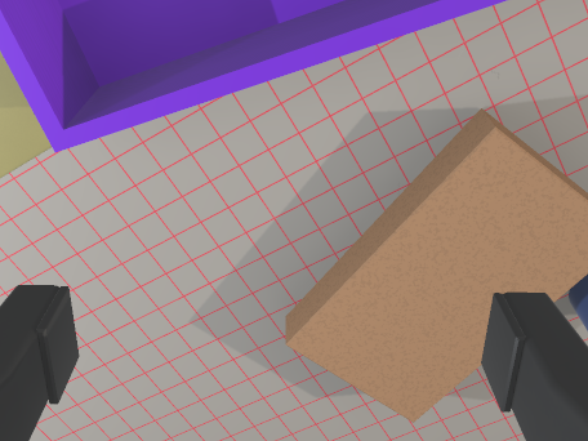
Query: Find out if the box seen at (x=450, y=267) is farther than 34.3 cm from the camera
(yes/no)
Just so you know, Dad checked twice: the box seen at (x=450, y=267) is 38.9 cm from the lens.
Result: yes
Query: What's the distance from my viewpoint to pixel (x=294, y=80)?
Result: Seen from the camera, pixel (x=294, y=80) lies at a depth of 36.9 cm.
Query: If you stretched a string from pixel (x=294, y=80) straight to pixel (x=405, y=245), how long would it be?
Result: Straight-line distance, pixel (x=294, y=80) to pixel (x=405, y=245): 11.1 cm.
